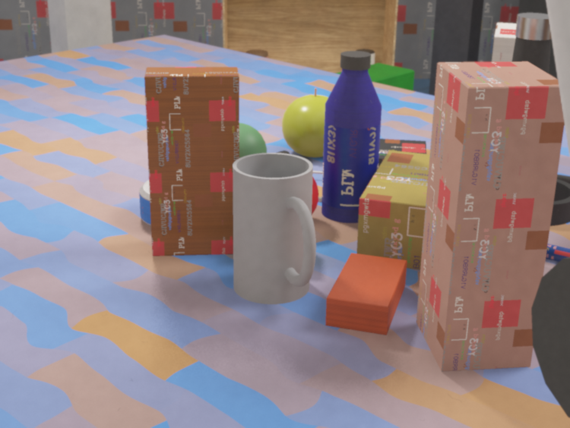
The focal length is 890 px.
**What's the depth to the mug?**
72 centimeters

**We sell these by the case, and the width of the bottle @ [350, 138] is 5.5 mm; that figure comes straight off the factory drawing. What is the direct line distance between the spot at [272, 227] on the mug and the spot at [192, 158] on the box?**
12.3 centimeters

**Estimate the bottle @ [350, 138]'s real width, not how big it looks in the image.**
About 5.5 centimeters, going by the photo. Is 5.5 mm a typo?

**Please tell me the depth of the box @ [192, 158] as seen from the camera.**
79.7 centimeters

